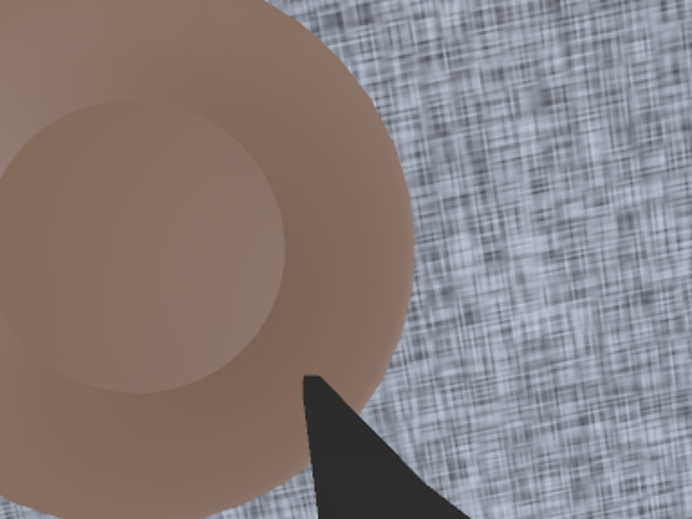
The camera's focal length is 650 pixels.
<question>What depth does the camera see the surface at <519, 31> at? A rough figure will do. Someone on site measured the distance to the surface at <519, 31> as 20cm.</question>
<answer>20cm</answer>
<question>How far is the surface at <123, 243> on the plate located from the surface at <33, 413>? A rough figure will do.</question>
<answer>Approx. 6cm</answer>
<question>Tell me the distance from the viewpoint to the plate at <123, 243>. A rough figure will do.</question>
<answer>Approx. 19cm</answer>
